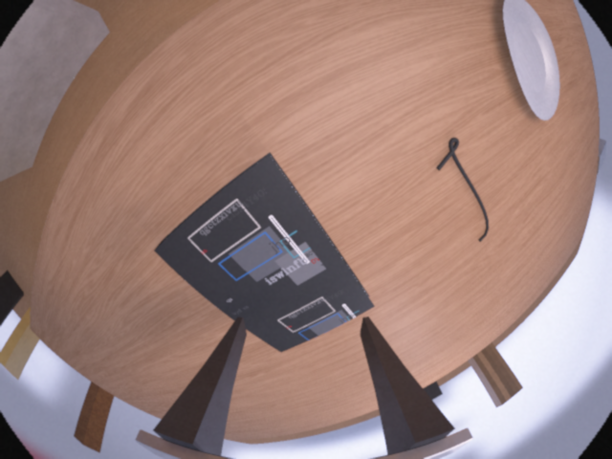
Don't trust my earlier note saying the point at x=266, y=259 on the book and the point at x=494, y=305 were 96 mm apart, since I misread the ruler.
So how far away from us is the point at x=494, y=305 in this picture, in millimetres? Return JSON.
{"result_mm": 361}
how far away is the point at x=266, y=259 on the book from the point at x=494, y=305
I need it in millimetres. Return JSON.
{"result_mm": 527}
